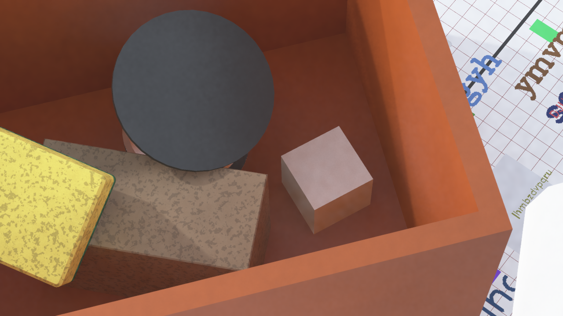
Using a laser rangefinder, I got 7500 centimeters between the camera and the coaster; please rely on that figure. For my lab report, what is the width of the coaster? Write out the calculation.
7500 centimeters can't be right, so I'll go by the picture.
Depth: about 87.2 cm
Opposite edges: (134, 32), (251, 149)
Apparent size = sqrt((251 - 134)^2 + (149 - 32)^2) = 165 px
Focal length: about 1410 px
Actual size = depth * apparent size / focal length = 87.2 * 165 / 1410 = 10.2 cm
